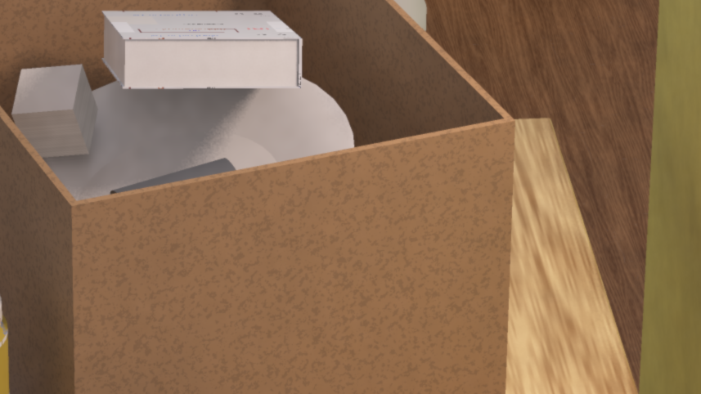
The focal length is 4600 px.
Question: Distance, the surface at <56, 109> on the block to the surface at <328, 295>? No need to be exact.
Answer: 1ft

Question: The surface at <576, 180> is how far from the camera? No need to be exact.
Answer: 16ft

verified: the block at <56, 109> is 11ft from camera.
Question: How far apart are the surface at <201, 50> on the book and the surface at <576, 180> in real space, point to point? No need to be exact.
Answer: 7ft

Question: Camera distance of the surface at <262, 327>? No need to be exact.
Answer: 10ft

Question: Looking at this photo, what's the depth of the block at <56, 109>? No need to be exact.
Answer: 11ft

